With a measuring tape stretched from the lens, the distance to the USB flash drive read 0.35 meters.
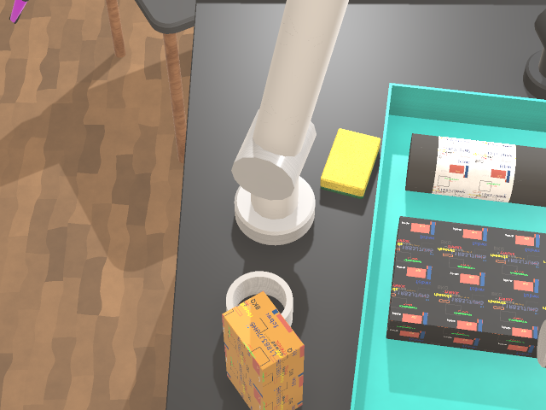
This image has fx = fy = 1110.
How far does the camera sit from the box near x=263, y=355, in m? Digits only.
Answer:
1.37
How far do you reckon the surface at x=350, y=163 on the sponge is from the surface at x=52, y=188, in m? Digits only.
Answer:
1.07
